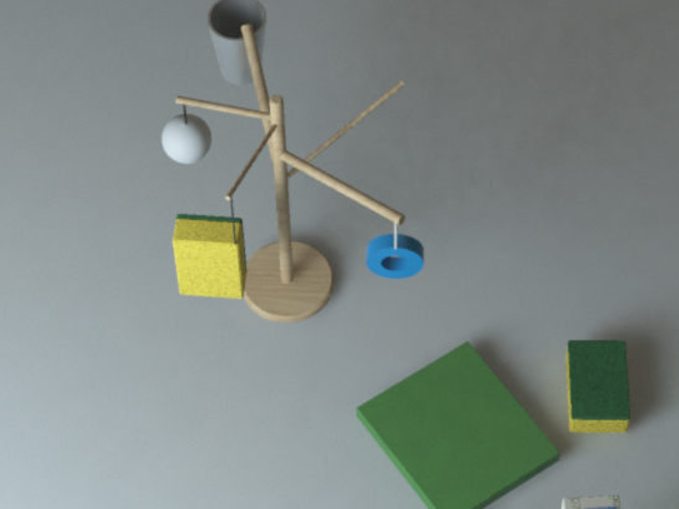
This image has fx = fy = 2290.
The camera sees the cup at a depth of 2.77 meters.
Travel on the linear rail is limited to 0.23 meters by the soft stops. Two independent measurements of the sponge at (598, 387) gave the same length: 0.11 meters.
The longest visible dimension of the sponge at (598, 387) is 0.11 meters.
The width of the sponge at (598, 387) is 0.07 meters.
